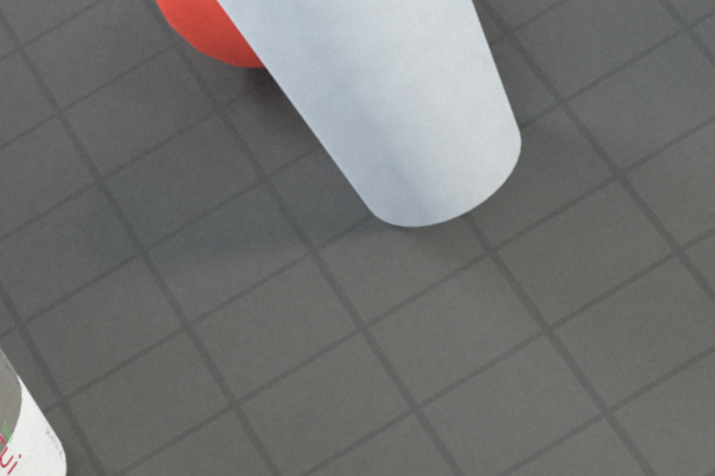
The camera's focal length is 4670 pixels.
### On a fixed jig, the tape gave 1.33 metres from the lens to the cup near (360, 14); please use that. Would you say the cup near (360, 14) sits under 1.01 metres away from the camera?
no

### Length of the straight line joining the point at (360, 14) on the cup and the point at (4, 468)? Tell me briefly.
0.17 metres

